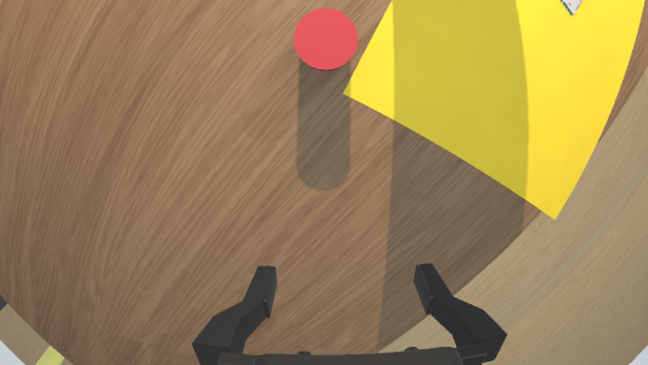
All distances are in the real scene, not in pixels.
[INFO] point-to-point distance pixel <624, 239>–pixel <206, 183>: 2.265 metres
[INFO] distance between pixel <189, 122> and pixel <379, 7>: 0.176 metres
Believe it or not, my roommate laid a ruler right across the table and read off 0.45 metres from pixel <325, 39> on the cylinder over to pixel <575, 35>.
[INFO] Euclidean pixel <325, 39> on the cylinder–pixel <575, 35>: 0.45 metres
